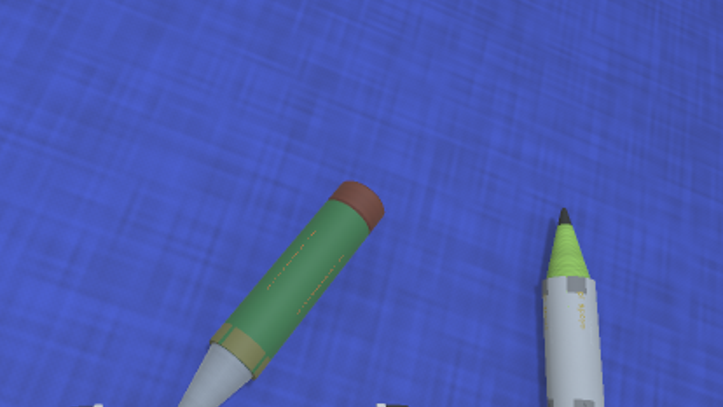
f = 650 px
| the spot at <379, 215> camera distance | 21.6 cm |
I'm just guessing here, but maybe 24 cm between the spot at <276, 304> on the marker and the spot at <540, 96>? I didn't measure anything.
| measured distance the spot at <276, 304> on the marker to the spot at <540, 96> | 14.9 cm |
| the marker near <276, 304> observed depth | 19.1 cm |
